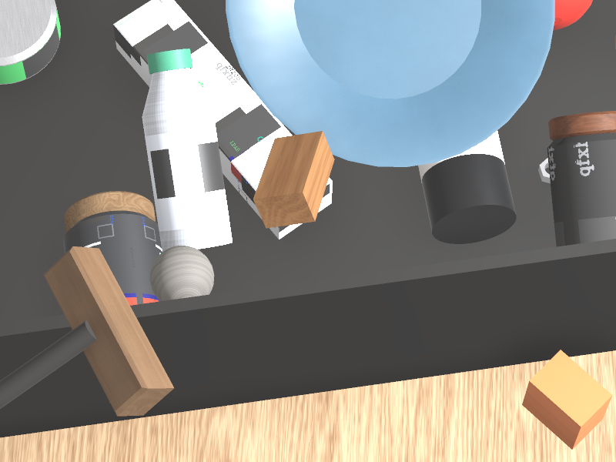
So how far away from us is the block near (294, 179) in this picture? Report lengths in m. 1.263 meters
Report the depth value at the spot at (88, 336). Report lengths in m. 1.008 meters
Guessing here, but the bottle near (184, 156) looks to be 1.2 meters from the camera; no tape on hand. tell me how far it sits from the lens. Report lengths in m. 1.318 meters
